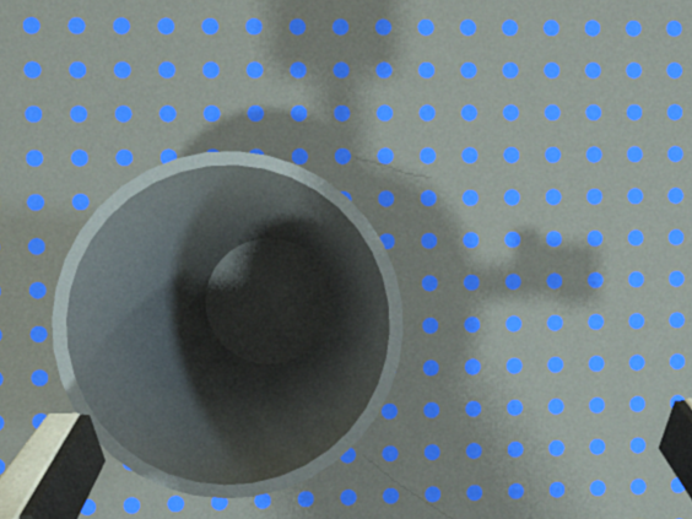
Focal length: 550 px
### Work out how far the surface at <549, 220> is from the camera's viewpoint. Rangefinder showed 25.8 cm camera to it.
25.8 cm

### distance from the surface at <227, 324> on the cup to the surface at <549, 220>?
15.7 cm

